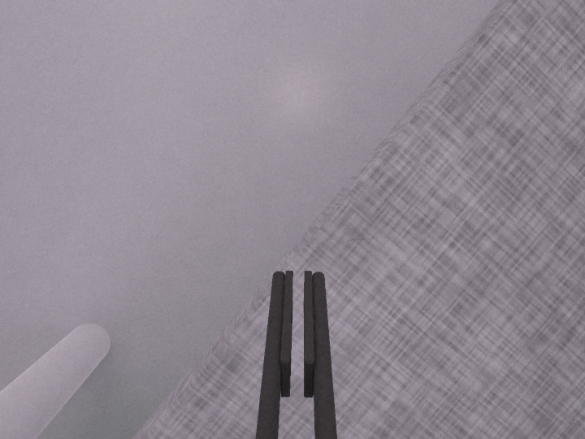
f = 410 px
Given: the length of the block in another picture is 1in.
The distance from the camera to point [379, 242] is 8in.
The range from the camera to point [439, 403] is 9in.
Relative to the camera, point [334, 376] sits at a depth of 9in.
